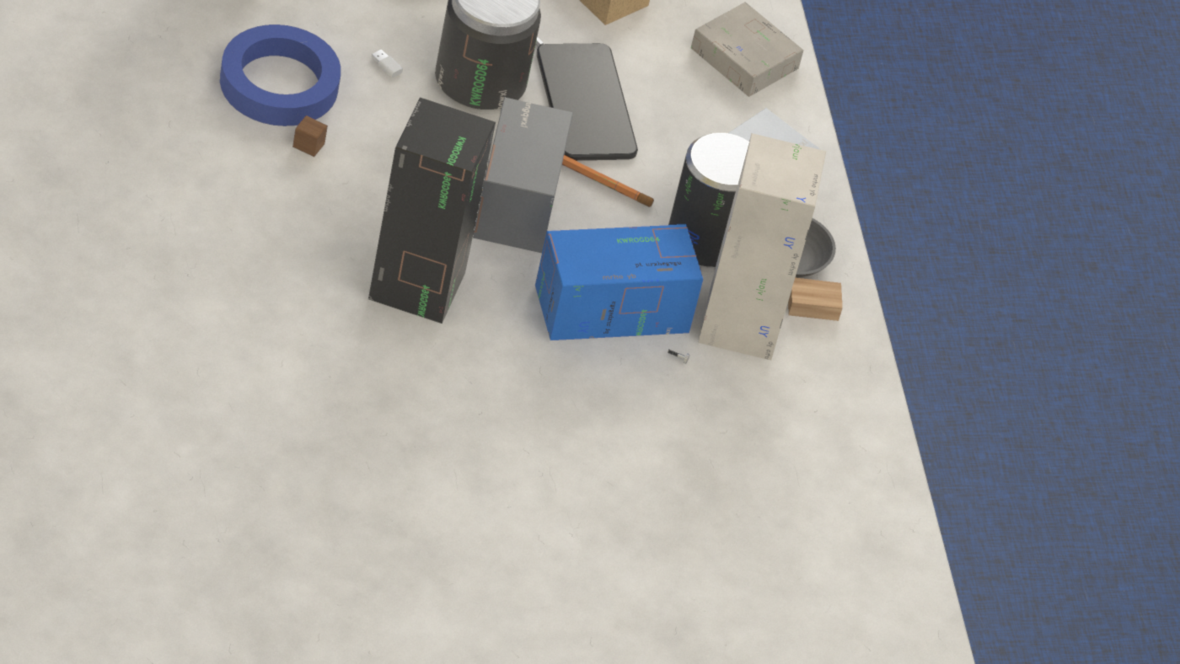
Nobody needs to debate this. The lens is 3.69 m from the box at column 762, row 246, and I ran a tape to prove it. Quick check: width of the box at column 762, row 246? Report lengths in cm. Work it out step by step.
Depth ~ 369.0 cm (as stated)
Opposite edges: (724, 237), (800, 257)
Apparent size = sqrt((800 - 724)**2 + (257 - 237)**2) = 79 px
Focal length ~ 4170 px
Physical size = depth * apparent size / focal length = 369.0 * 79 / 4170 = 7.0 cm
